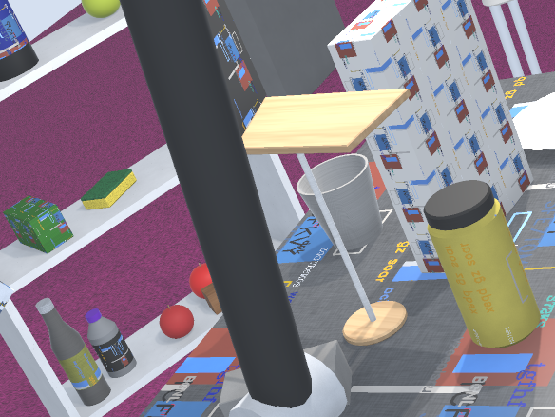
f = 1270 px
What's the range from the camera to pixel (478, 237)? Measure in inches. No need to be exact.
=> Around 44in.
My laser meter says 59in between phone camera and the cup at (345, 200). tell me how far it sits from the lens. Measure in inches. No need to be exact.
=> 59in.
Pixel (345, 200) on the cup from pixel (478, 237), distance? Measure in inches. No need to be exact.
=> Around 13in.
